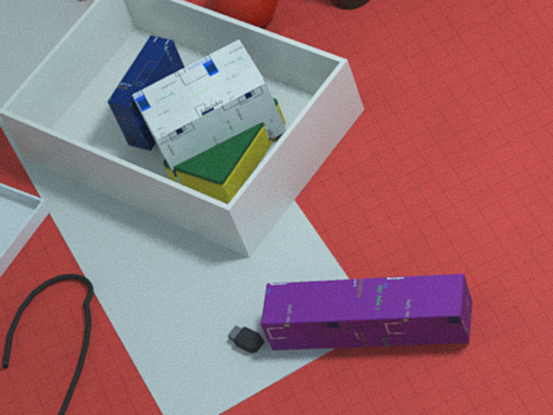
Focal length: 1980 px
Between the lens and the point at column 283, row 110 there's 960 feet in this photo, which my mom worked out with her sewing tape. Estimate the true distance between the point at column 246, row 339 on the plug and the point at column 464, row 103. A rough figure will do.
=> 1 foot
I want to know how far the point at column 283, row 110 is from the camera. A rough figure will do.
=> About 7 feet, going by the photo. Is 960 feet a typo?
